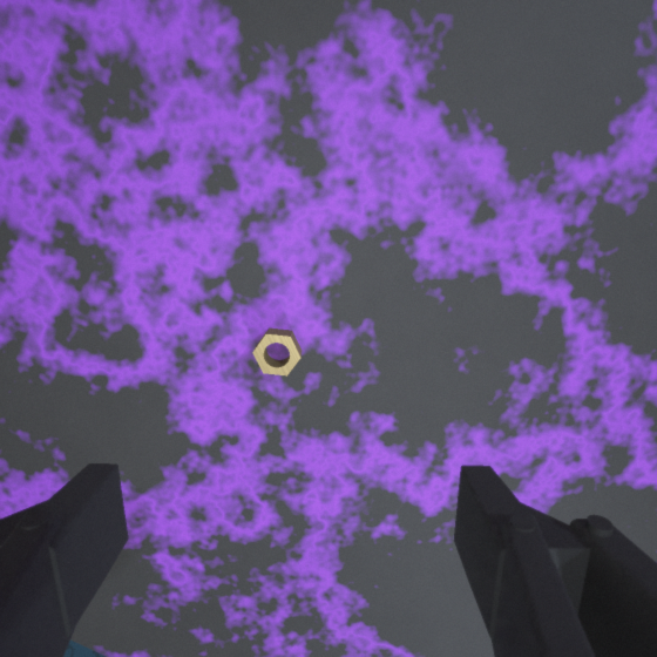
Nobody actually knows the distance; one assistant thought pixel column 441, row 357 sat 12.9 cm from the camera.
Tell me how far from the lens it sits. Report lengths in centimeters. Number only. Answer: 29.8
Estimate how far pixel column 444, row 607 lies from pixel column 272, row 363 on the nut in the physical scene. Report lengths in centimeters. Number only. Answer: 23.7
